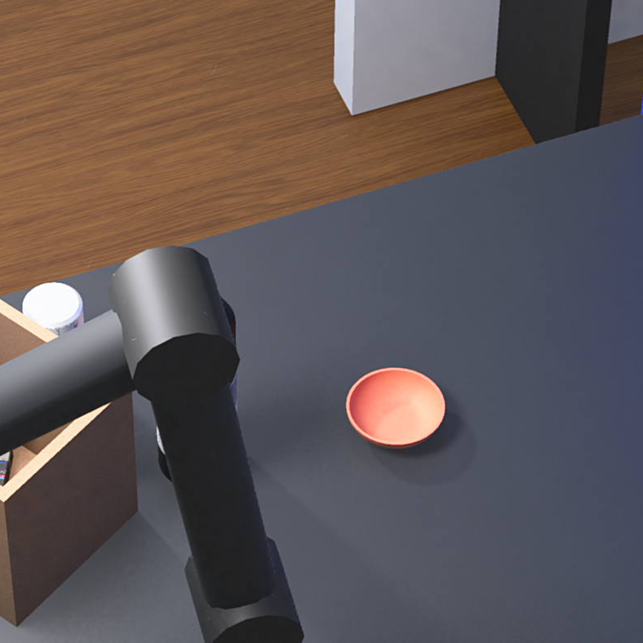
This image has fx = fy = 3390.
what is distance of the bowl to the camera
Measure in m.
3.79

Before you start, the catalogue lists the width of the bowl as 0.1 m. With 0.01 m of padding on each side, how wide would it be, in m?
0.12

